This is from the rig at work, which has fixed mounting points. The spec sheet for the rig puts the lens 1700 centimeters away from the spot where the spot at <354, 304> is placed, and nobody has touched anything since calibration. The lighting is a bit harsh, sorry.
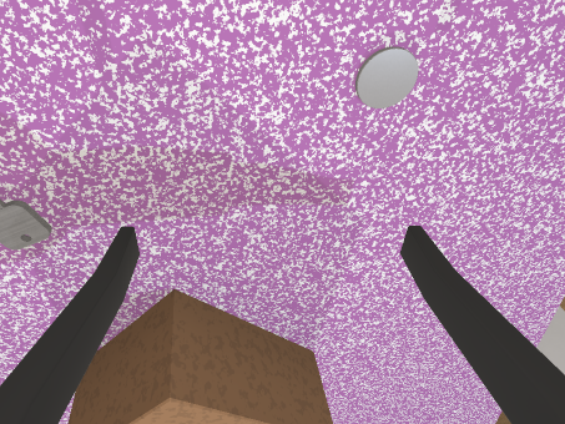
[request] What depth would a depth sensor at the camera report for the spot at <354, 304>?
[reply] About 22.1 centimeters, going by the photo. Is 1700 centimeters a typo?
